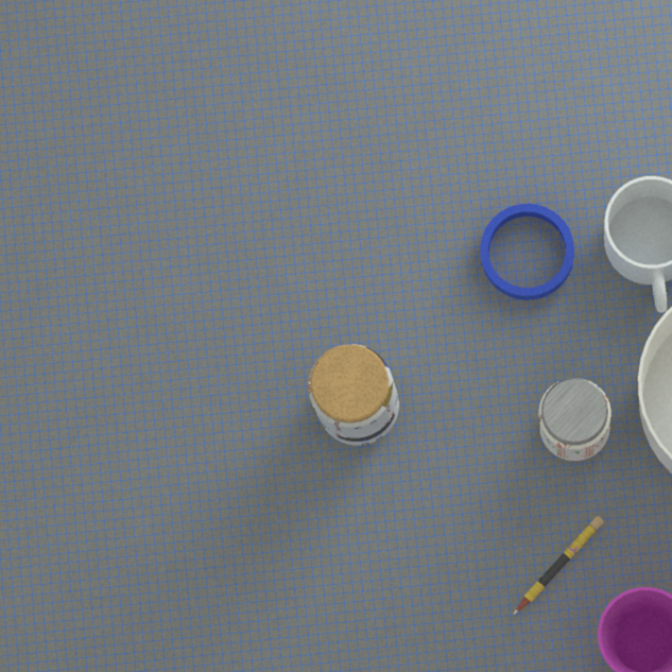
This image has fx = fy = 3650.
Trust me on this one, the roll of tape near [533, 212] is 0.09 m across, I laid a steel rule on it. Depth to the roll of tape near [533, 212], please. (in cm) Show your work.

True span = 9.0 cm (your figure)
Opposite edges: (480, 252), (573, 252)
Apparent span = 573 − 480 = 93 px
Distance = focal length × true span ÷ apparent span = 3650 × 9.0 ÷ 93 = 353.2 cm
